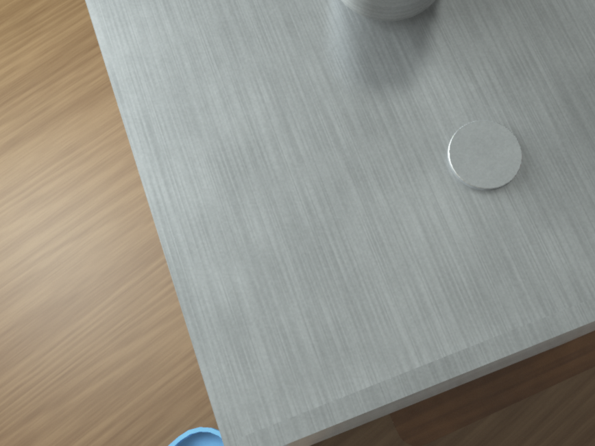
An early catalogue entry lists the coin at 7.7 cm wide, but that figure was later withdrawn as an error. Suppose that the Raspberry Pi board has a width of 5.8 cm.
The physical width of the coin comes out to 2.2 cm.
